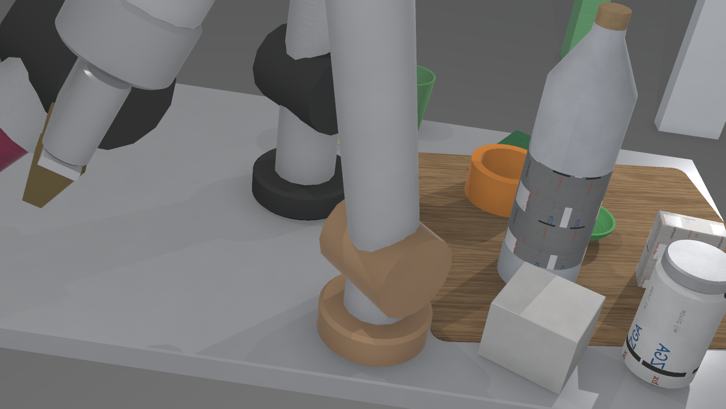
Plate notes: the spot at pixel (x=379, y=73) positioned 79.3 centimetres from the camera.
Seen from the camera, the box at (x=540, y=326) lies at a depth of 99 centimetres.
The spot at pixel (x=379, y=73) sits 79.3 centimetres from the camera.
